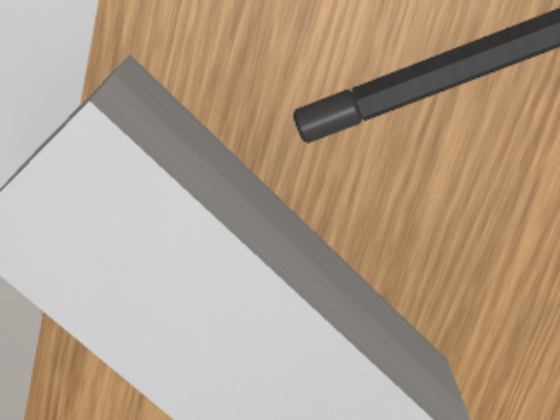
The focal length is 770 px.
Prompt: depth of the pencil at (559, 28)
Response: Its depth is about 16.9 centimeters.

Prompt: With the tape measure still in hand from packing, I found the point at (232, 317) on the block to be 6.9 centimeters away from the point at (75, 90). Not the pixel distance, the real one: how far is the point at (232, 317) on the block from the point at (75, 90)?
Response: It comes to 6.9 centimeters.

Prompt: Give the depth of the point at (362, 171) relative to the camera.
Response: 19 centimeters.

